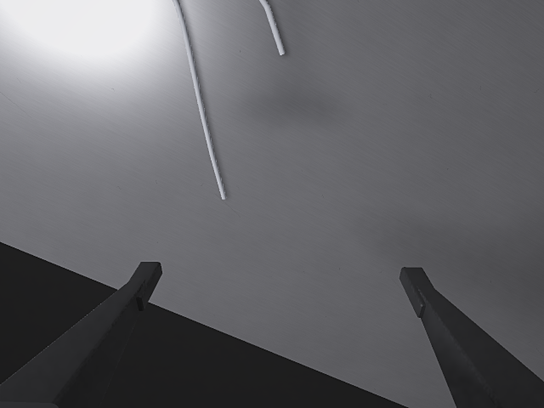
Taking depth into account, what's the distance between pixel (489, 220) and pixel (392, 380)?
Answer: 0.23 metres.
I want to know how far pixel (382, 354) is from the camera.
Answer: 0.384 metres.
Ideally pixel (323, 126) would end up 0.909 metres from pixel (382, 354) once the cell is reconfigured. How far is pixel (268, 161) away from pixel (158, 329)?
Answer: 1.463 metres.
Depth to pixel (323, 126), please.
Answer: 0.27 metres.
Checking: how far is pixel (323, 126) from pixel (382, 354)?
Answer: 0.278 metres.
